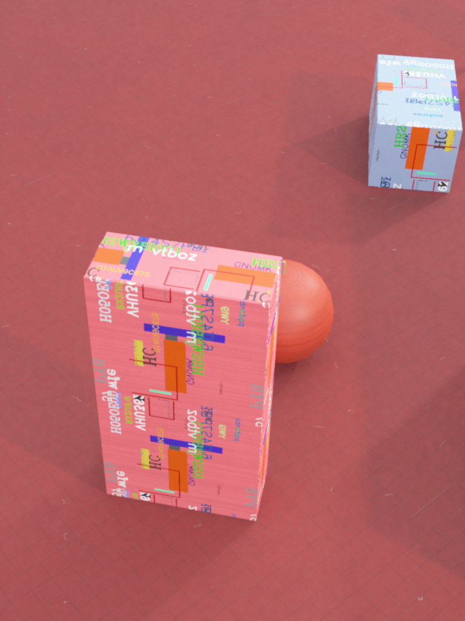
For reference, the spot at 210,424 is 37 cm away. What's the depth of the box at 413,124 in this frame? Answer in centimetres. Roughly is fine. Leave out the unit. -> 57
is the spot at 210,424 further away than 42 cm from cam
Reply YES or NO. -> NO
